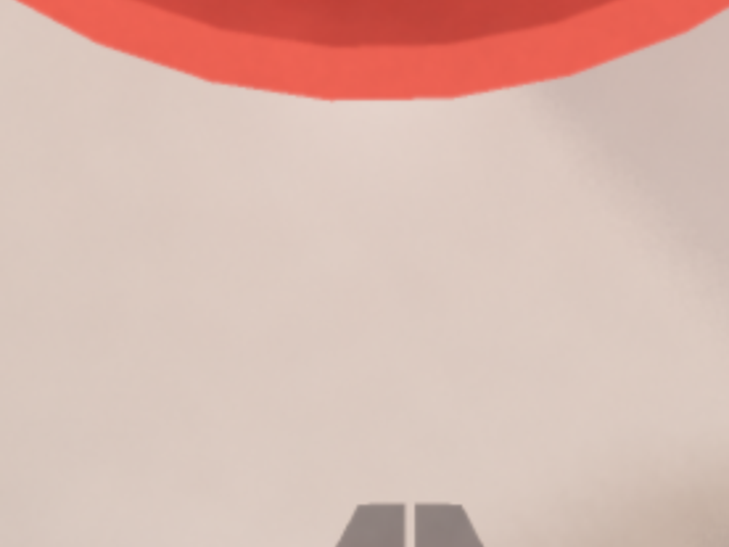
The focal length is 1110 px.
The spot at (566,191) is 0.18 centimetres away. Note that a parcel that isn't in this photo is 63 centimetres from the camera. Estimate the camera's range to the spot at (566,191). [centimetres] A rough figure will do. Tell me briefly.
It looks closer to 17 centimetres, so I'd double-check that 0.18 centimetres.
